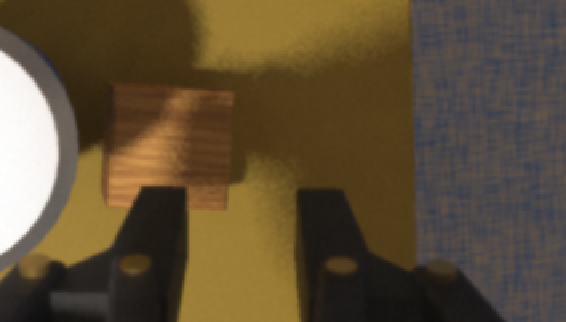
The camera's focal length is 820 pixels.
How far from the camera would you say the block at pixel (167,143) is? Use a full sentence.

The block at pixel (167,143) has a depth from the camera of 10.1 inches.

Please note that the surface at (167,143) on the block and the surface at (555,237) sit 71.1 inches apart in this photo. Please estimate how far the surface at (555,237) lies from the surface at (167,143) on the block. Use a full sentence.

The straight-line distance between the surface at (167,143) on the block and the surface at (555,237) is 71.1 inches.

